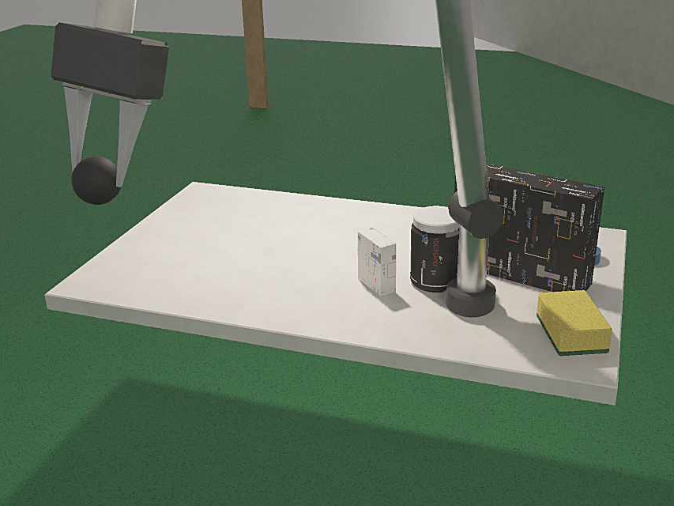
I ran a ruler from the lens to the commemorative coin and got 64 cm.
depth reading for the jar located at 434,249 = 125.3 cm
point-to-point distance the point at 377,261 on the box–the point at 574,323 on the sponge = 31.1 cm
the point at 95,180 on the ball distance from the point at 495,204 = 53.9 cm
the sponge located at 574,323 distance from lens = 112.6 cm
